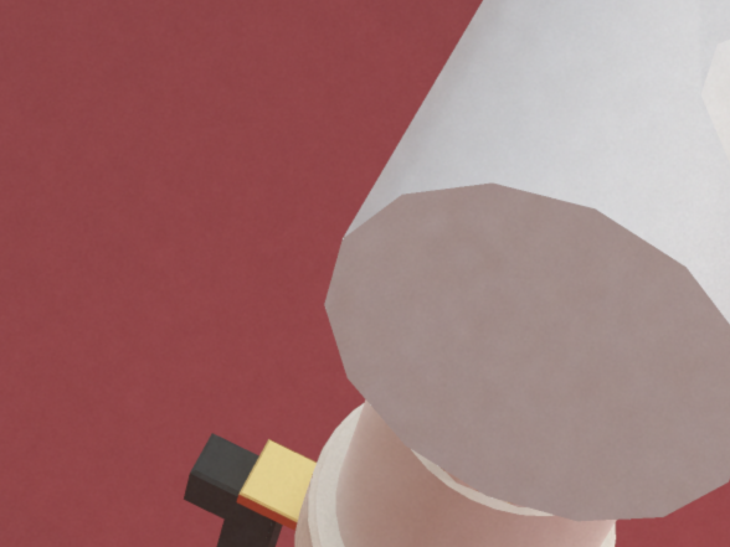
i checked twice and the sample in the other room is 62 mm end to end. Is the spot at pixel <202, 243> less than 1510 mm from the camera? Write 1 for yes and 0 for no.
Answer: 1
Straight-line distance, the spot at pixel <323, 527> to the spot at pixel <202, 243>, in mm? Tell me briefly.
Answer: Approximately 377 mm.
